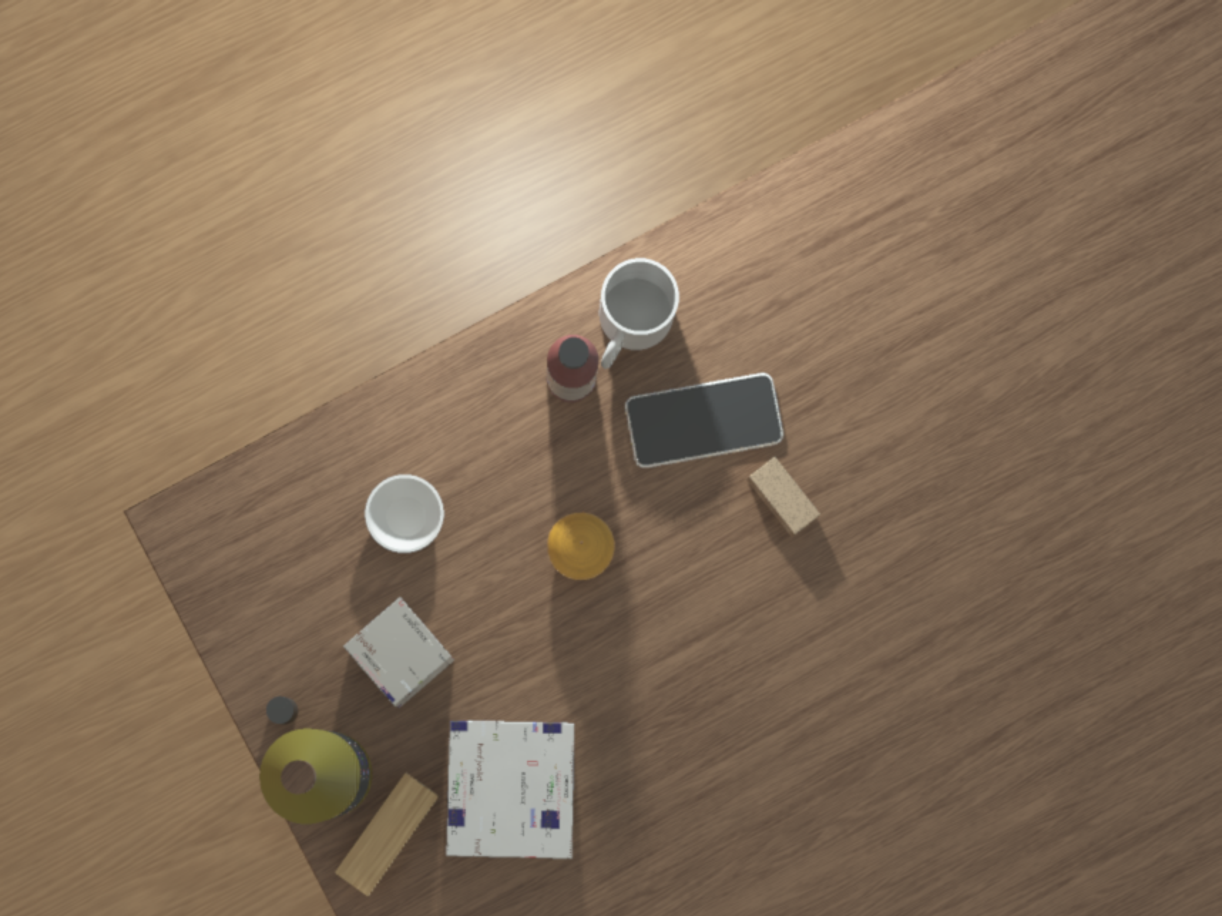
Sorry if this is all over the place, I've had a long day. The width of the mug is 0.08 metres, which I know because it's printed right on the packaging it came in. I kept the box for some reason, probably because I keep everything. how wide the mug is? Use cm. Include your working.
Real size ≈ 8.0 cm (your figure)
So the width is 8.0 cm.
